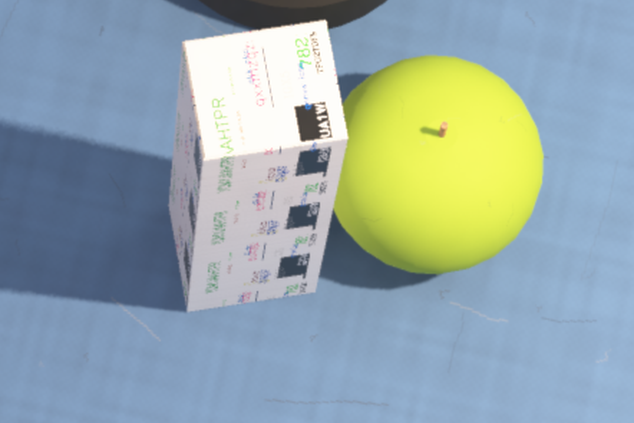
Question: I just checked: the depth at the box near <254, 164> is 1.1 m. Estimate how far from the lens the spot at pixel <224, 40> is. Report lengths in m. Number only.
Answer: 1.1

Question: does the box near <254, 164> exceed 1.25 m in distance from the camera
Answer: No

